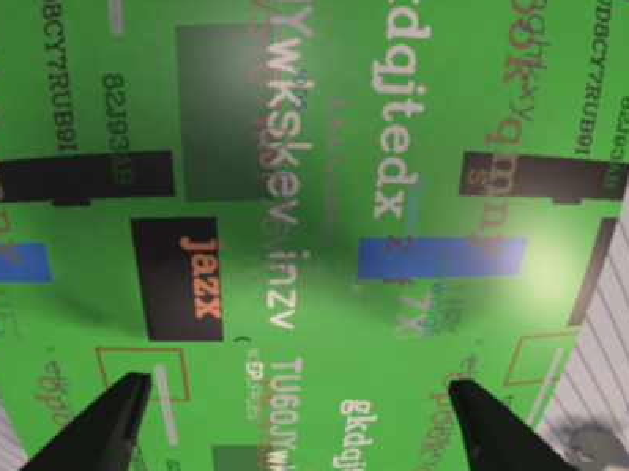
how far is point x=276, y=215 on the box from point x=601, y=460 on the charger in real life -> About 25.5cm
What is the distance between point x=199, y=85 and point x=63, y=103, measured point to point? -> About 3.8cm
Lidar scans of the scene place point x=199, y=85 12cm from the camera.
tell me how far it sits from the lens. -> 12cm
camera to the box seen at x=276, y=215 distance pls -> About 13.9cm
